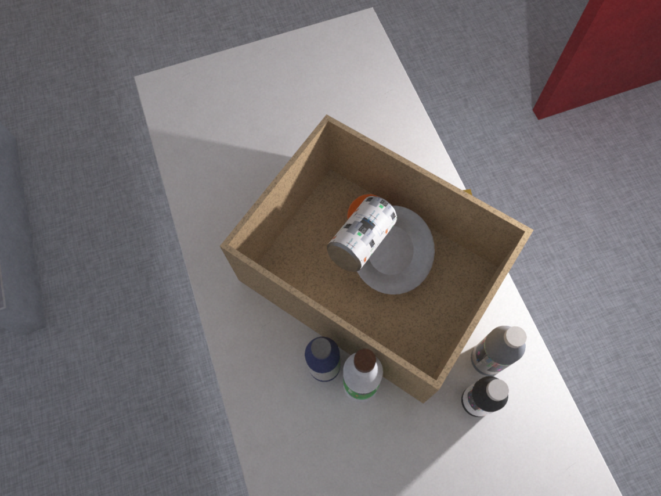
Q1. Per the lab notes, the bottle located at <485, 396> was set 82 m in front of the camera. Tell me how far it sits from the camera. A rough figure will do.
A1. 82 m can't be right. It looks like about 82 cm.

